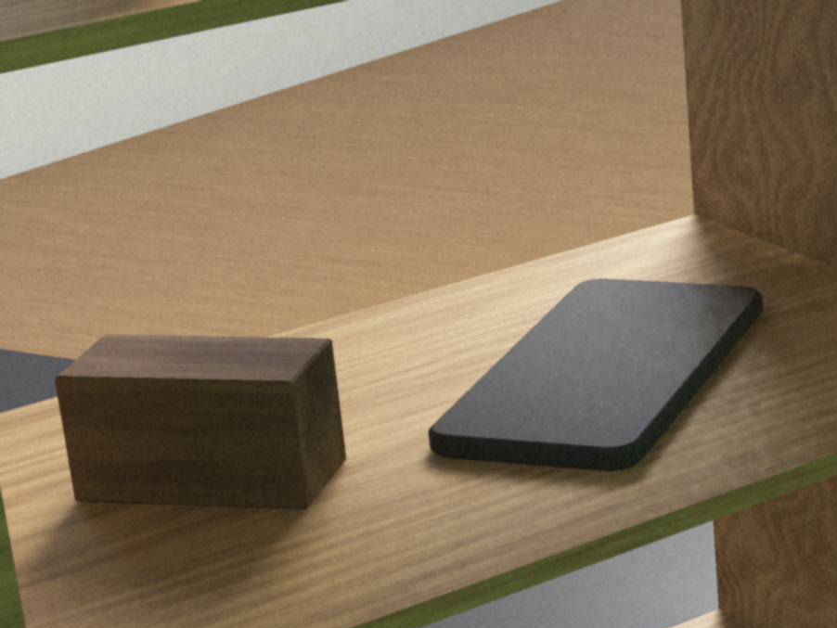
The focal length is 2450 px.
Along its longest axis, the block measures 87 millimeters.
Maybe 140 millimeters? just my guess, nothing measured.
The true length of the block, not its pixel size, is 87 millimeters.
